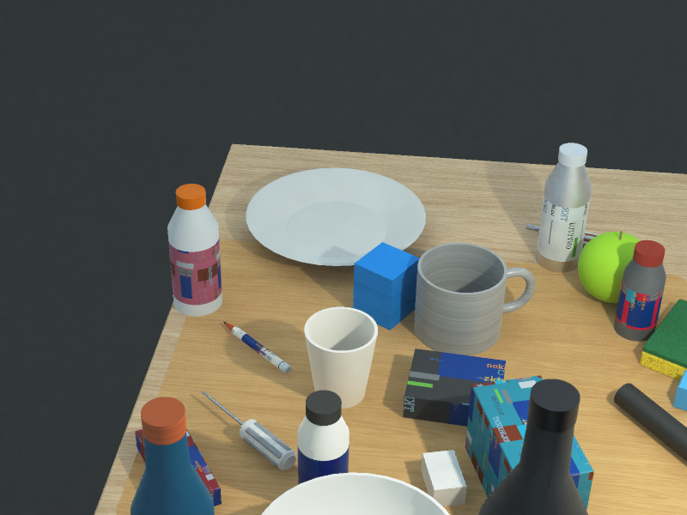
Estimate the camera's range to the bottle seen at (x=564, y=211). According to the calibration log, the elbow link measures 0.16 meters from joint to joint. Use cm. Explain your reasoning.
Physical size ≈ 4.9 cm
Endpoints: (543, 204), (588, 211)
Size in pixels = √((588 - 543)² + (211 - 204)²) = 46 px
Focal length ≈ 1200 px
Depth = focal length × physical size / size in pixels = 1200 × 4.9 / 46 = 127.8 cm
